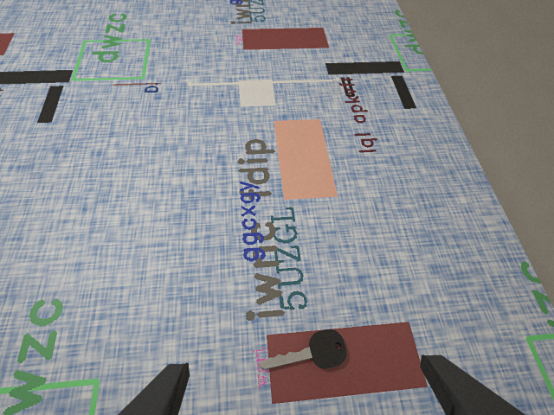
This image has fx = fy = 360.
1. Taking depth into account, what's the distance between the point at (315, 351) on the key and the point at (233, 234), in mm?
96 millimetres
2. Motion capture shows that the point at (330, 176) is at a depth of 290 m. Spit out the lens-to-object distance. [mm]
It looks closer to 289 millimetres, so I'd double-check that 290 m.
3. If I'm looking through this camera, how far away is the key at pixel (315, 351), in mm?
213 millimetres
